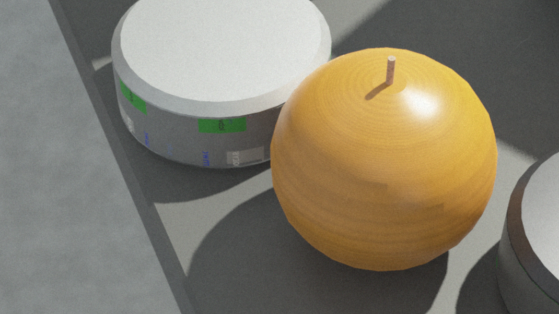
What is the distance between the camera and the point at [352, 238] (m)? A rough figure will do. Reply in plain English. The distance between the lens and the point at [352, 238] is 0.36 metres.
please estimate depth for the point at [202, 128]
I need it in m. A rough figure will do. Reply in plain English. The distance between the lens and the point at [202, 128] is 0.41 metres.
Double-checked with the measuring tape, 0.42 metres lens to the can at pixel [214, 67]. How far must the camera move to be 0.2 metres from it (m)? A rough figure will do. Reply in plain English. That would be 0.22 metres.
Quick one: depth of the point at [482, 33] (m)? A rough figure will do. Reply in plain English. The point at [482, 33] is at a depth of 0.49 metres.
